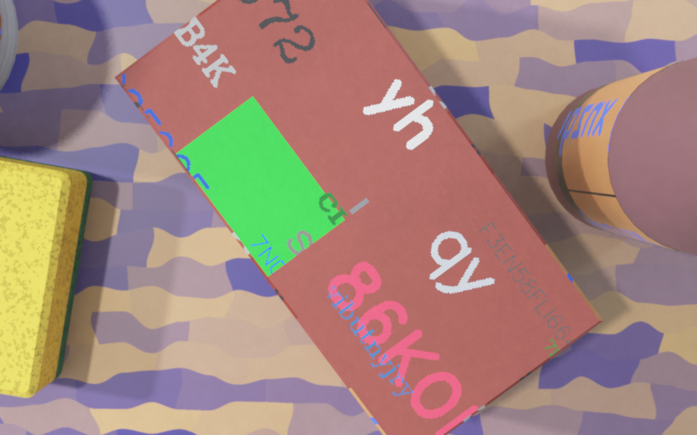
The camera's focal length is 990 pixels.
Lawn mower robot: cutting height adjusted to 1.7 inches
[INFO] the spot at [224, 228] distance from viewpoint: 12.2 inches.
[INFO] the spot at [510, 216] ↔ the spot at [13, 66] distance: 6.5 inches.
